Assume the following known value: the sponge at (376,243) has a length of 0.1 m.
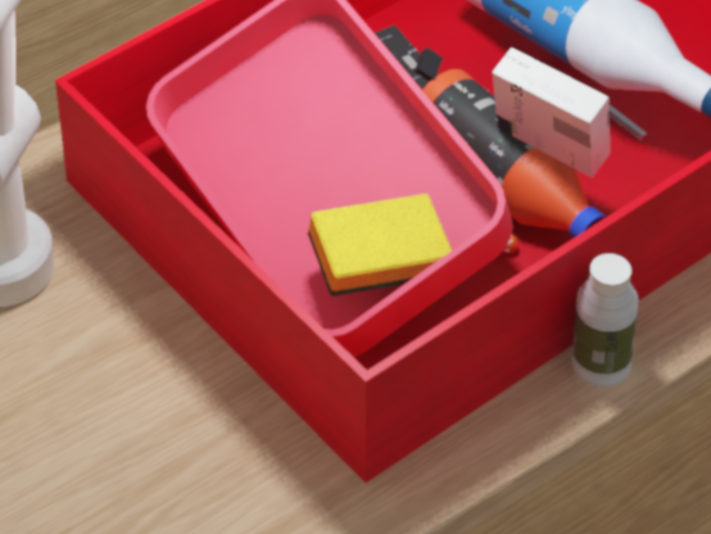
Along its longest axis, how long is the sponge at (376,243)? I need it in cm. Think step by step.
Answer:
Physical size = 10.0 cm (from the question)
Answer: 10.0 cm
